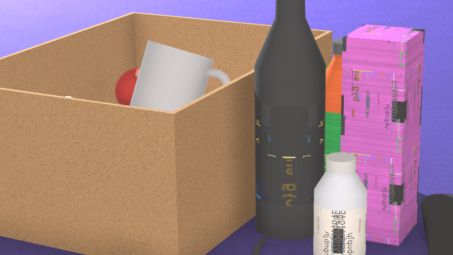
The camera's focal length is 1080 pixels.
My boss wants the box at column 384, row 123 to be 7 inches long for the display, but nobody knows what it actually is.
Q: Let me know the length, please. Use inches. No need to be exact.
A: 9 inches.
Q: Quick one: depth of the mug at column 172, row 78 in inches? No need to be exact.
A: 50 inches.
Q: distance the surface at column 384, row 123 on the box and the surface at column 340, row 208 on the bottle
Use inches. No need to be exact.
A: 4 inches.
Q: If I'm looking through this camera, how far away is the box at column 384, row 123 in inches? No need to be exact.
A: 44 inches.
